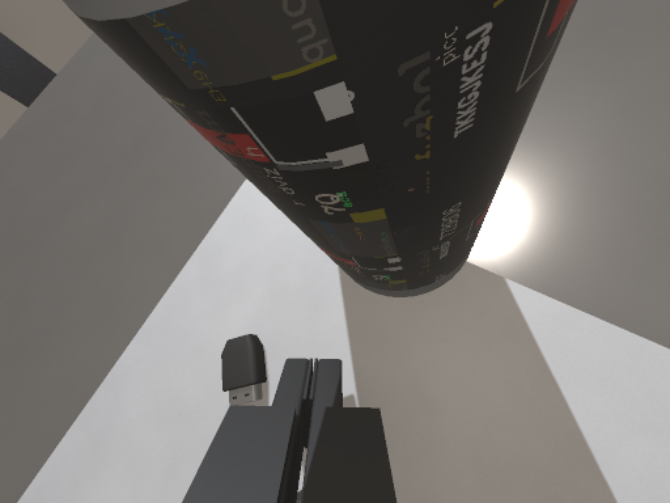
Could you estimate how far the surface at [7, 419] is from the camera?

17.5 centimeters

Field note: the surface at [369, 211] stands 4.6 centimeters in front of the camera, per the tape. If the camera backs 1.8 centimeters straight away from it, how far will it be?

6.4 centimeters

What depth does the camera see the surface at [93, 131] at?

27.9 centimeters

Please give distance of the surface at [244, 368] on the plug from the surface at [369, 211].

10.6 centimeters

